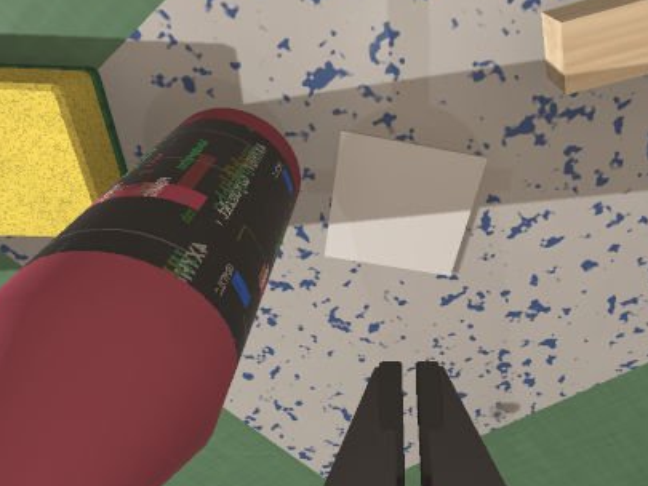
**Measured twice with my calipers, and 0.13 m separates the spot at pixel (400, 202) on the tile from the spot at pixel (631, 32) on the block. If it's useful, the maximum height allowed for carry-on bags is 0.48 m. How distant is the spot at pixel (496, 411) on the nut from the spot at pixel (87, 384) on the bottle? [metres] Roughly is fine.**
Straight line: 0.3 m.

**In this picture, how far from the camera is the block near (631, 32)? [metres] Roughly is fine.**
The camera is 0.18 m from the block near (631, 32).

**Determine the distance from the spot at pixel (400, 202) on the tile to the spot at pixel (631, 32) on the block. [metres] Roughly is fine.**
0.13 m

